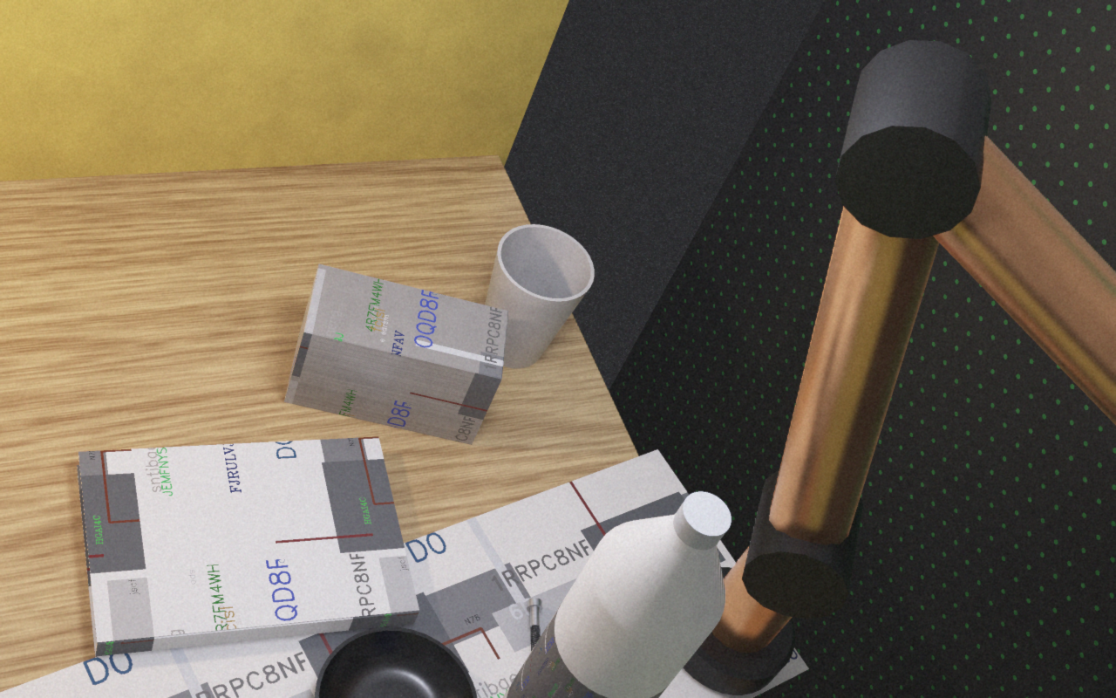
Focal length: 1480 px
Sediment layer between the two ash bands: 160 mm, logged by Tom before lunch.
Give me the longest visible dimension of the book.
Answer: Somewhere around 231 mm.
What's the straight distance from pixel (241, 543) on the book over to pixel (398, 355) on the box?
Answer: Roughly 186 mm in a straight line.
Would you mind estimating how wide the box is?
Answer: It measures about 161 mm.
